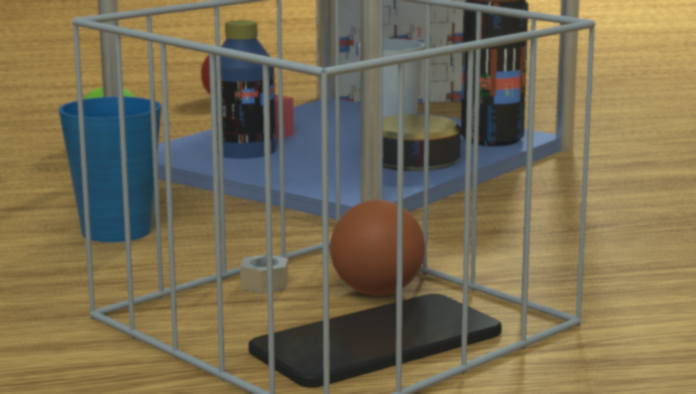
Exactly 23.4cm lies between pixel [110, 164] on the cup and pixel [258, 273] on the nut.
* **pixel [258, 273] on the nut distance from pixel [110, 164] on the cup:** 23.4cm.
